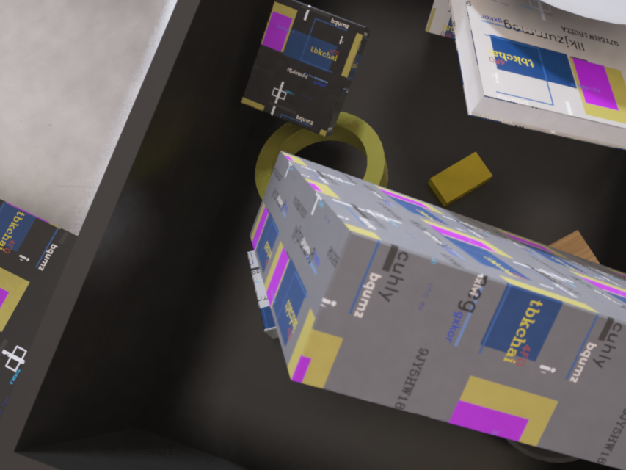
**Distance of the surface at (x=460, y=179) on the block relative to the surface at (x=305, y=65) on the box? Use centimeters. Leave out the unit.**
17.7

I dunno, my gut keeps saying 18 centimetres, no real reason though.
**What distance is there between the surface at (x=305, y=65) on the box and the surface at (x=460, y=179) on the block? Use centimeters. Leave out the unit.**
17.7

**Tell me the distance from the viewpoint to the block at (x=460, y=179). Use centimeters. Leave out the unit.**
56.6

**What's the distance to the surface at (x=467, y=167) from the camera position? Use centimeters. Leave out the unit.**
56.8

